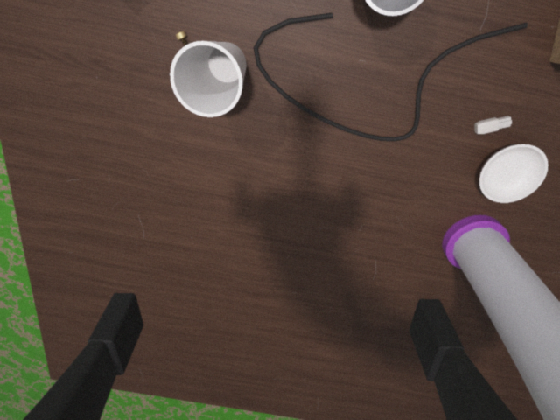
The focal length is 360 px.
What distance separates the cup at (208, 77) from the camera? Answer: 42.7 centimetres
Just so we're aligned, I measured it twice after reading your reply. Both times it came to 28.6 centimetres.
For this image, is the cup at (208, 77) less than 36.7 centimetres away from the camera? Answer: yes
